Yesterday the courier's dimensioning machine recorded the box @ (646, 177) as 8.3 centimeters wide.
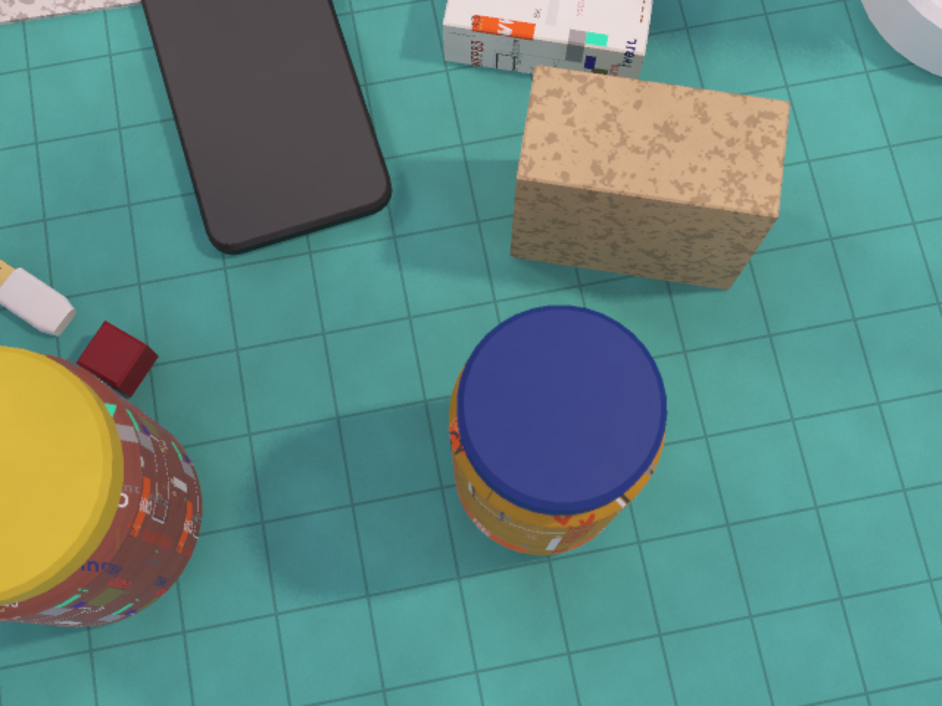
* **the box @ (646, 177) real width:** 8.3 centimeters
